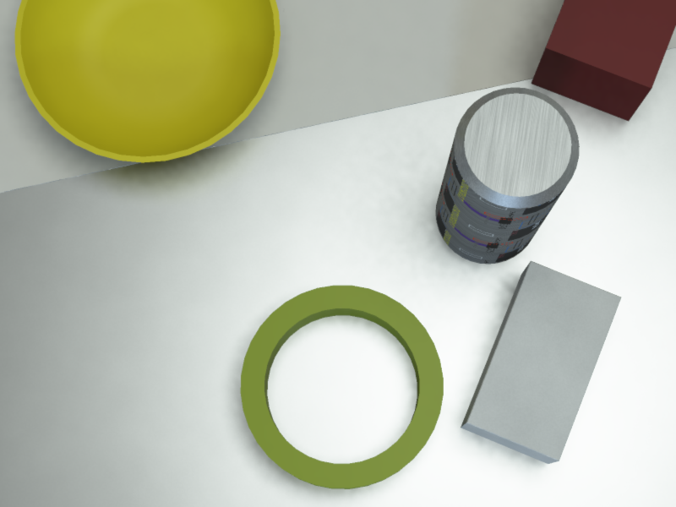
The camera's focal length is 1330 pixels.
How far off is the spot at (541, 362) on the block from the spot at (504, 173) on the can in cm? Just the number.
12.2
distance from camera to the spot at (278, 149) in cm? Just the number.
69.6
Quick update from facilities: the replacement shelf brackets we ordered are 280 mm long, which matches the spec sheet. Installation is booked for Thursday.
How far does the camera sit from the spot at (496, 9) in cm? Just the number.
70.9
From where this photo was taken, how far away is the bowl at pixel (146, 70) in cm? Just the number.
70
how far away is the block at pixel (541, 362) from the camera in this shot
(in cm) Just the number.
63.6
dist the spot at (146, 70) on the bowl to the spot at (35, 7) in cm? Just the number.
6.5
